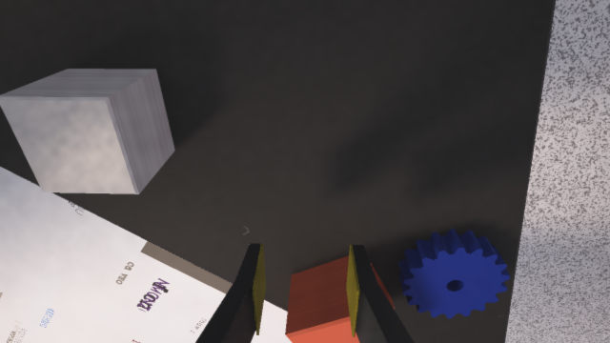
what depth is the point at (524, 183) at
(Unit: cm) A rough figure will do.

15 cm

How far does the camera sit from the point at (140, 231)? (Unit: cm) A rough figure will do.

18 cm

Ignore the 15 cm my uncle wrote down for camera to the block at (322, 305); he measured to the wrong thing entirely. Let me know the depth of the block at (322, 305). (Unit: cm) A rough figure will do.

16 cm

